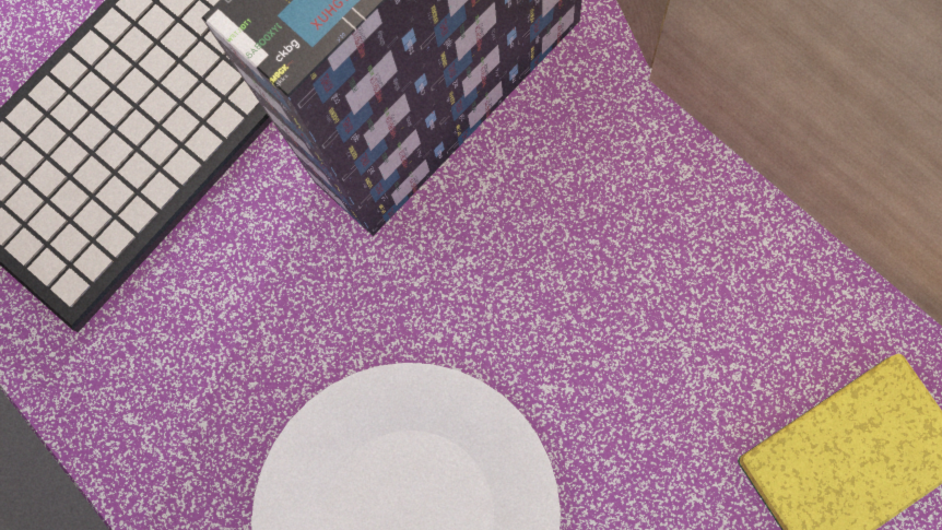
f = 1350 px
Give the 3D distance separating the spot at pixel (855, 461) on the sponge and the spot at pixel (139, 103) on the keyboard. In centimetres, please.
47.3

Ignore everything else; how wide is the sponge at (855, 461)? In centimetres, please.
7.3

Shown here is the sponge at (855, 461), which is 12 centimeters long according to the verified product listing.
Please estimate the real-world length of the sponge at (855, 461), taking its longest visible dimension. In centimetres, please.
12

